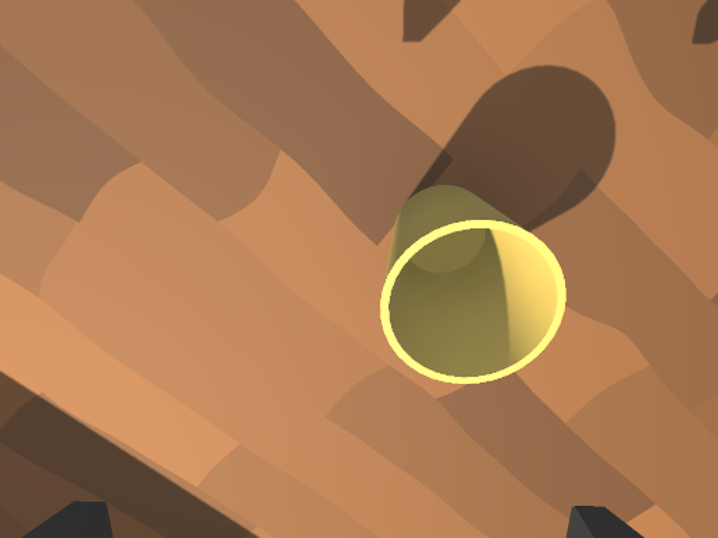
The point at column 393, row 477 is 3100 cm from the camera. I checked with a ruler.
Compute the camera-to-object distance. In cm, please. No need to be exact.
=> That 3100 cm doesn't fit this picture. I'd estimate 34 cm.
